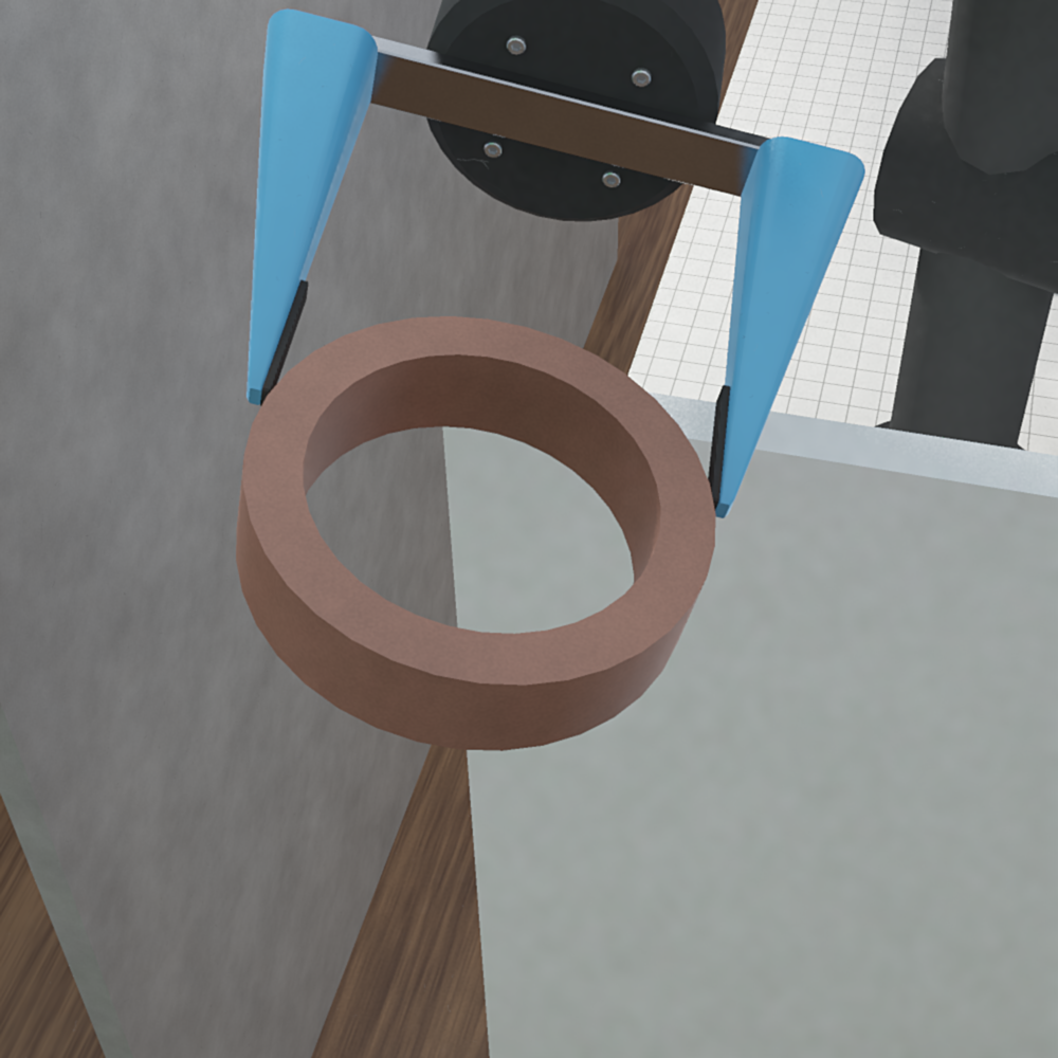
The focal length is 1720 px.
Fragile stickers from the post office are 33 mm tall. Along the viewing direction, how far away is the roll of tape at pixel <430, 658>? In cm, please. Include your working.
Actual size ≈ 9.6 cm
Edges: (243, 474), (698, 594)
Apparent size = √((698 - 243)² + (594 - 474)²) = 471 px
Distance = focal length · actual size / apparent size = 1720 · 9.6 / 471 = 35.1 cm
